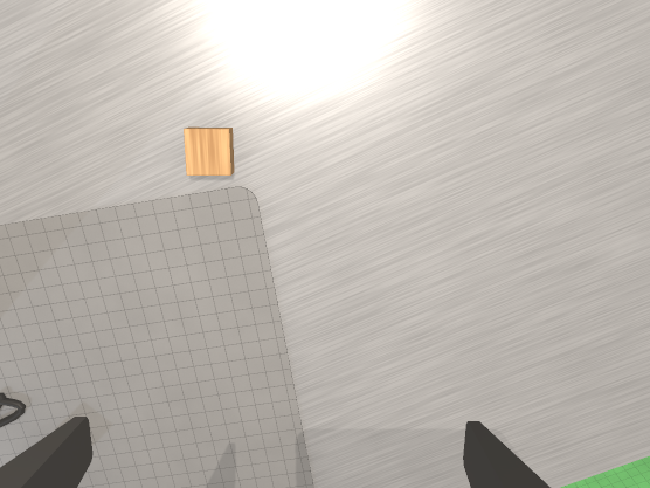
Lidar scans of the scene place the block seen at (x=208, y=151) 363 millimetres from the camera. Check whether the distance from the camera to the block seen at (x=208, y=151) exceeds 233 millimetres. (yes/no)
yes
